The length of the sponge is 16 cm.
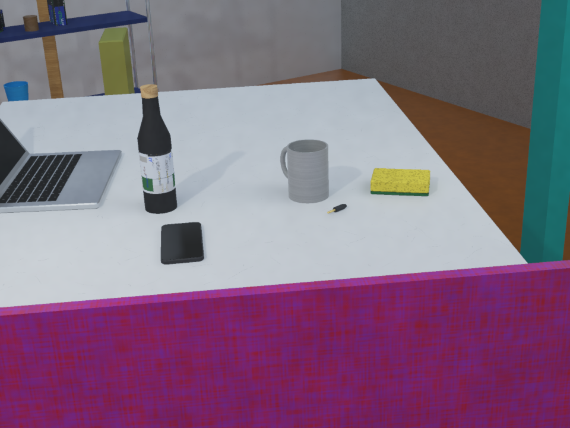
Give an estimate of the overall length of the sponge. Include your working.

Actual size = 16.0 cm (your figure)
There's nothing to calculate: the length is 16.0 cm.
